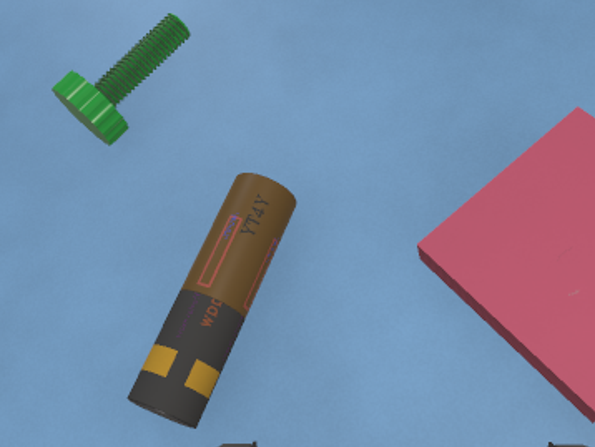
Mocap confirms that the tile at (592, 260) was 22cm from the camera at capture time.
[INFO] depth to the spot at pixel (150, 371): 23cm
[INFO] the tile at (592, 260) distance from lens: 22cm
